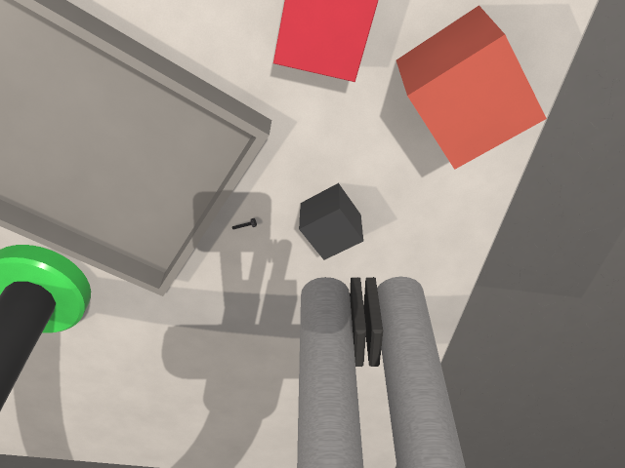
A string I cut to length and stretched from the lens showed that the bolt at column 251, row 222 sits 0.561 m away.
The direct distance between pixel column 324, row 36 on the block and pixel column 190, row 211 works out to 0.235 m.
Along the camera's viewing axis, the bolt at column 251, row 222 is 0.561 m out.
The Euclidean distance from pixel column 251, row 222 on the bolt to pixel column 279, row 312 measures 0.142 m.
